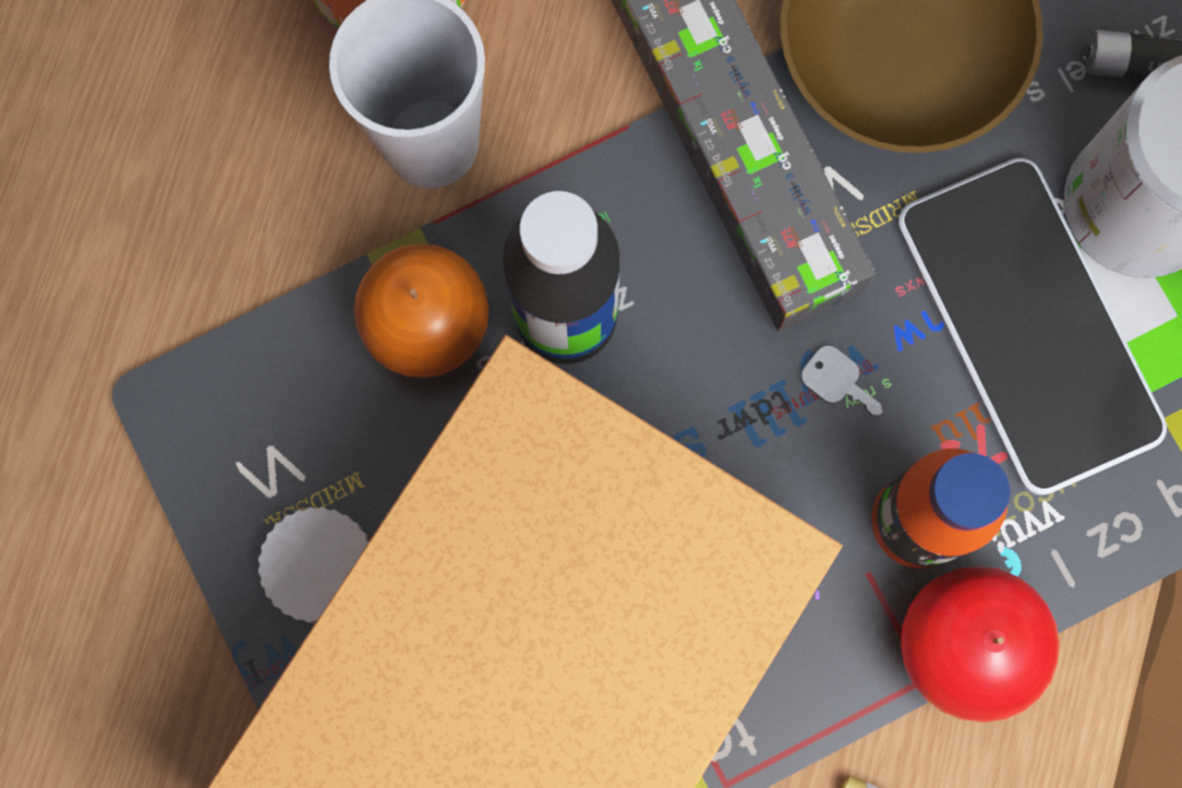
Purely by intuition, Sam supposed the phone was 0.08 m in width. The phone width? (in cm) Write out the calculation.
Distance ~ 82.7 cm
Opposite edges: (960, 359), (1100, 292)
Span in the image = sqrt((1100 - 960)**2 + (359 - 292)**2) = 155 px
Focal length ~ 1760 px
Real span = distance * span in the image / focal length = 82.7 * 155 / 1760 = 7.3 cm
